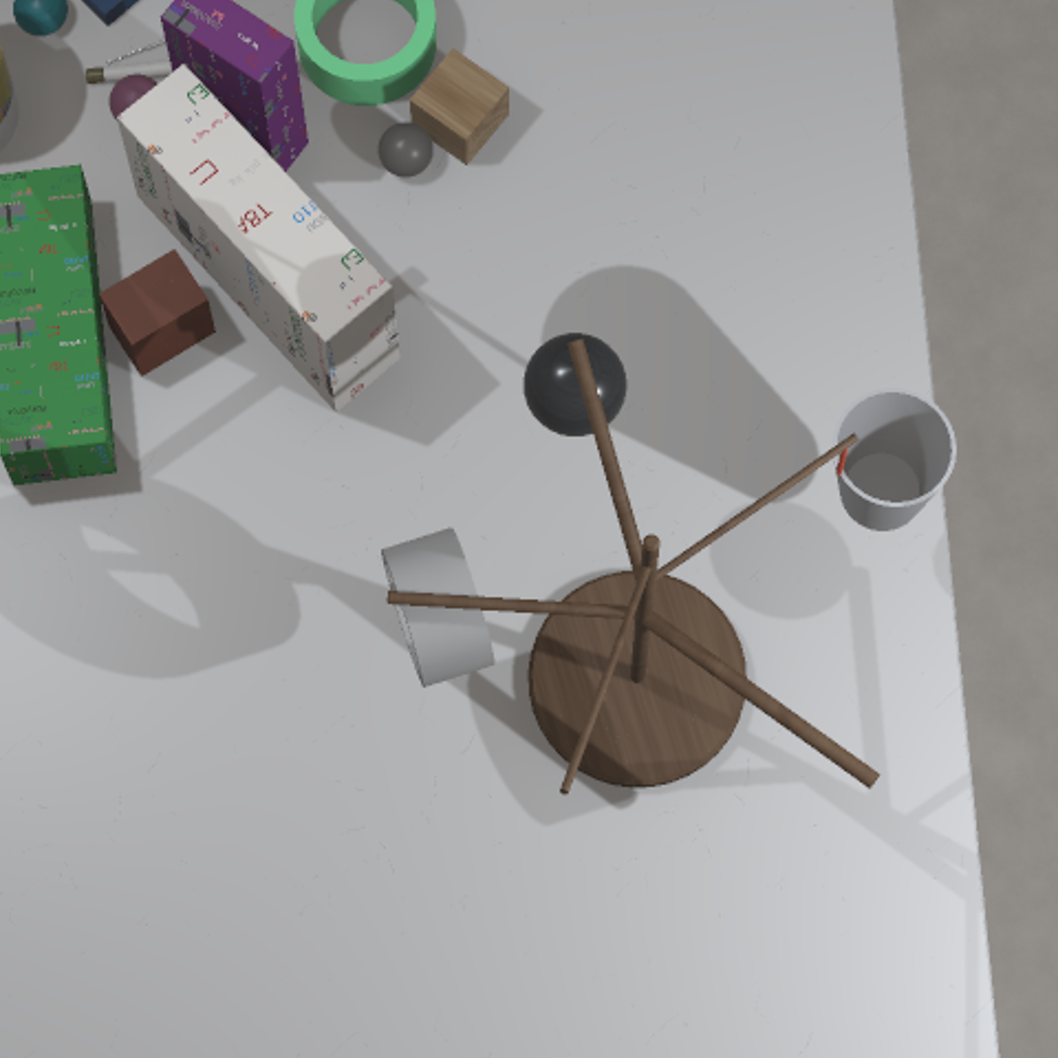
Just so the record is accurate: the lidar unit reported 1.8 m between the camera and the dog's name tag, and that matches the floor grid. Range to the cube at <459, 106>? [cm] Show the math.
Real size ≈ 6.1 cm
Endpoints: (428, 79), (493, 132)
Size in the image = √((493 - 428)² + (132 - 79)²) = 84 px
Focal length ≈ 3880 px
Depth = focal length × real size / size in the image = 3880 × 6.1 / 84 = 281.8 cm
